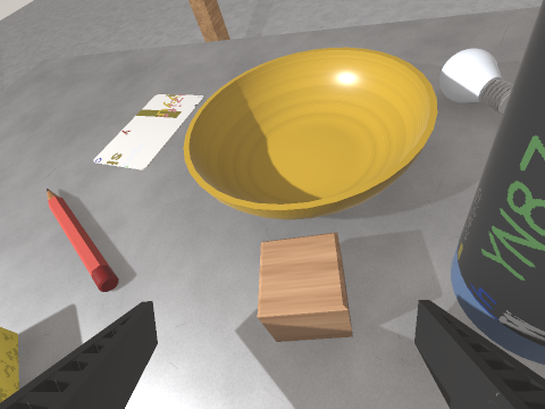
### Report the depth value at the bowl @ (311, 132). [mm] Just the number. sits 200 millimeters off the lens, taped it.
200

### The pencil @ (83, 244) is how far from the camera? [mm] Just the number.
180

